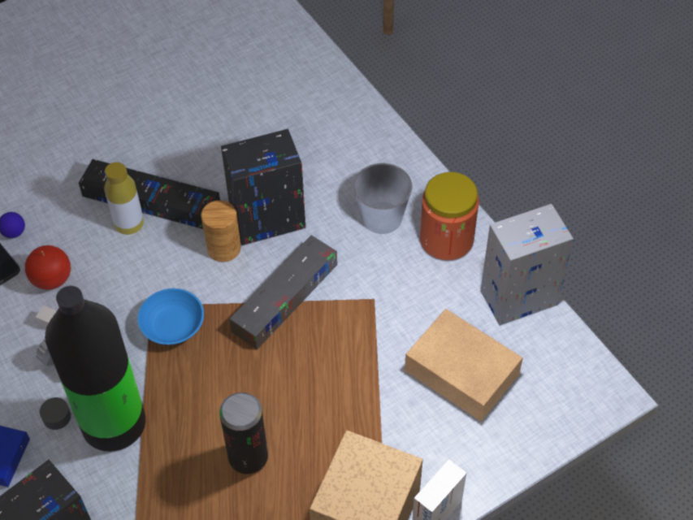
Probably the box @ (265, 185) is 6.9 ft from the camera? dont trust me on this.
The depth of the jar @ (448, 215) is 5.7 ft.
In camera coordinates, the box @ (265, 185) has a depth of 5.8 ft.
